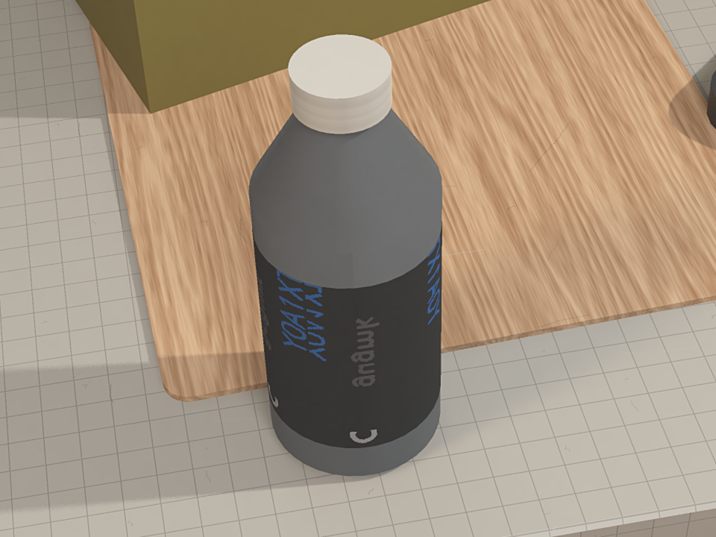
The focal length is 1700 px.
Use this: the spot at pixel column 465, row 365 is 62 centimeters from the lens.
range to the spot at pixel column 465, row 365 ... 62 centimeters
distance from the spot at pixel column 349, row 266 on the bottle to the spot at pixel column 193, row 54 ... 23.2 centimeters
